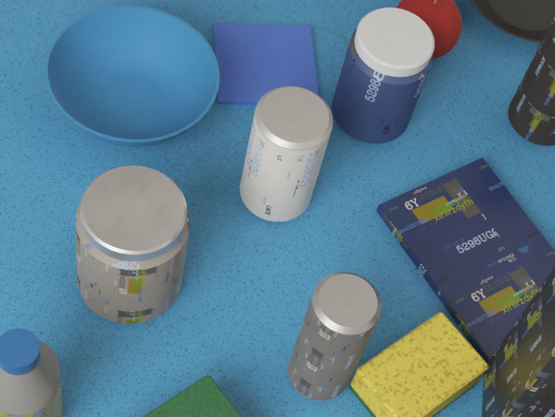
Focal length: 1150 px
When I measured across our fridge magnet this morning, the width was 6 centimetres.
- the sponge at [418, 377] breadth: 6.7 centimetres
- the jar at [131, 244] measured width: 8.6 centimetres
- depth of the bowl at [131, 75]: 109.7 centimetres
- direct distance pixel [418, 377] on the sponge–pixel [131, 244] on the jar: 26 centimetres
